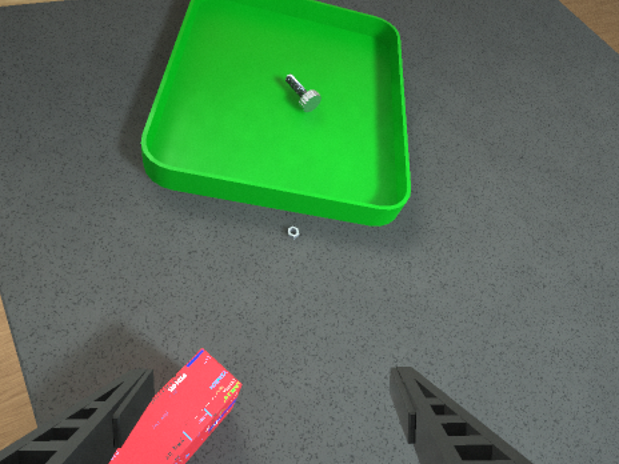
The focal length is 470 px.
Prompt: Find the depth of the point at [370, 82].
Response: 55.6 centimetres

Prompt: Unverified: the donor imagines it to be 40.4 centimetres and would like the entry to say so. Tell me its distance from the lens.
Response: 55.6 centimetres

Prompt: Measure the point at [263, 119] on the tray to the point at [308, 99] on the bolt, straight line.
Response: 5.2 centimetres

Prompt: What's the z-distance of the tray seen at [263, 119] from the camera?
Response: 48.5 centimetres

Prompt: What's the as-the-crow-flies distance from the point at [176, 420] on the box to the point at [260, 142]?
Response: 28.8 centimetres

